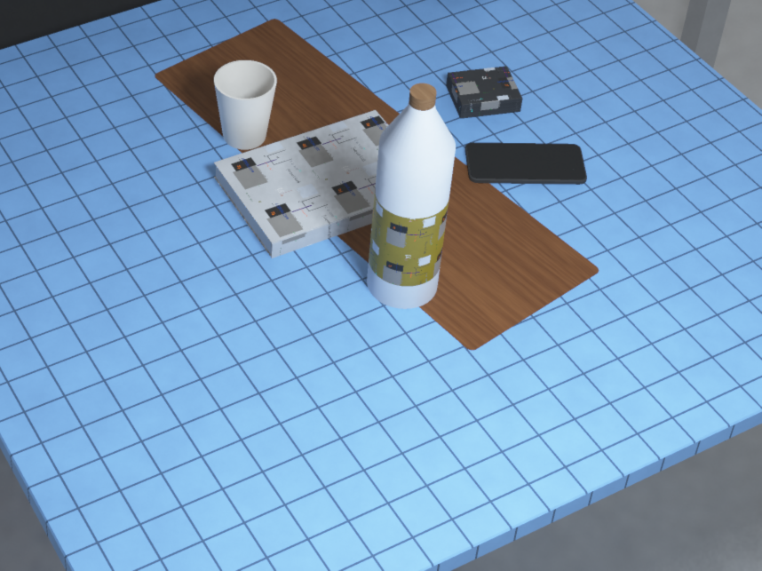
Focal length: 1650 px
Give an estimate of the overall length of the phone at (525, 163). 16 cm
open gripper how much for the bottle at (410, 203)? 9 cm
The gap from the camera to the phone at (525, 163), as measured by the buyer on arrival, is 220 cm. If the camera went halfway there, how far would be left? 110 cm
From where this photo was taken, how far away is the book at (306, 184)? 214 cm
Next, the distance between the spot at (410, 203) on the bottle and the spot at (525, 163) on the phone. 36 cm
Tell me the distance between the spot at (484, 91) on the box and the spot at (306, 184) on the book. 32 cm
